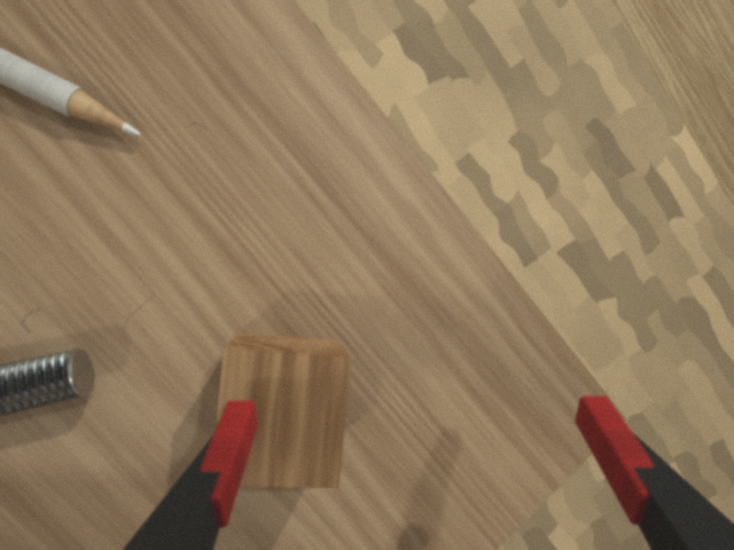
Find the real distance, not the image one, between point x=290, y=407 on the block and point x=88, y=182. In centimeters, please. 10.4cm.
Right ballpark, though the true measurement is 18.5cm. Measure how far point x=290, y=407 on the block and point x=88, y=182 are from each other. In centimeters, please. 18.5cm.
